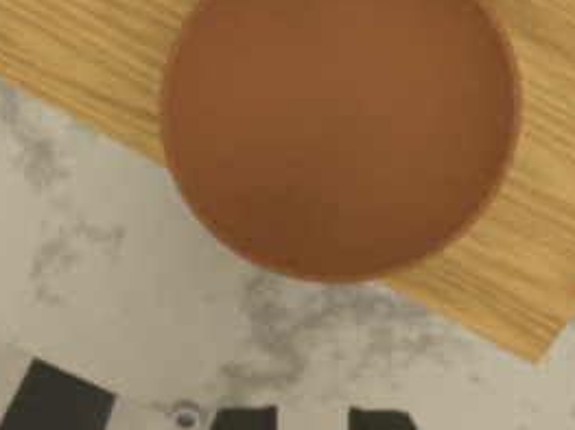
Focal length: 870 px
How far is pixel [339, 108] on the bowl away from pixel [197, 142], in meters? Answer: Straight line: 0.06m.
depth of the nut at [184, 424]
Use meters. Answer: It's roughly 0.414m from the lens.
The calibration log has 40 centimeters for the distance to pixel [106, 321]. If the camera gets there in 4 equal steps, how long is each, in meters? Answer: That comes to 0.1m.
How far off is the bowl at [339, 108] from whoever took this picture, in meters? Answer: 0.359m.
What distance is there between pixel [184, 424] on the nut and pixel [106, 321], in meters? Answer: It comes to 0.062m.
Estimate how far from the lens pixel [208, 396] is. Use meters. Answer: 0.414m.
